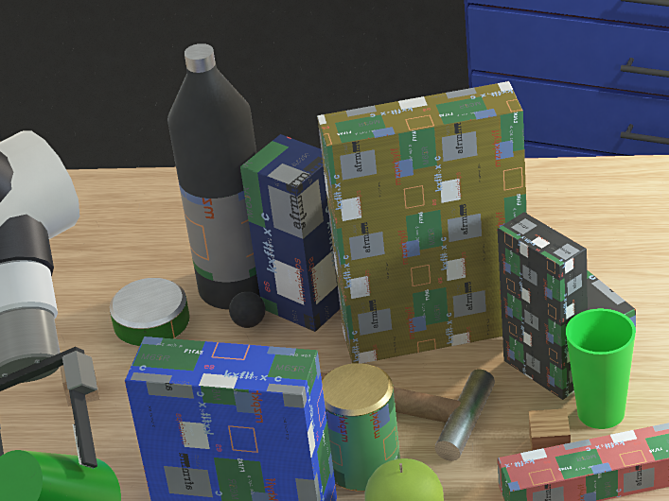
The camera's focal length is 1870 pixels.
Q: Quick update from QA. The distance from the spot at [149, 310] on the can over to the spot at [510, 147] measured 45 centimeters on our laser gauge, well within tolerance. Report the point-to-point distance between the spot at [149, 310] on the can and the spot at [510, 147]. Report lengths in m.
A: 0.45 metres.
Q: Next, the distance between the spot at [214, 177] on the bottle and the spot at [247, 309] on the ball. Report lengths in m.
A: About 0.16 metres.
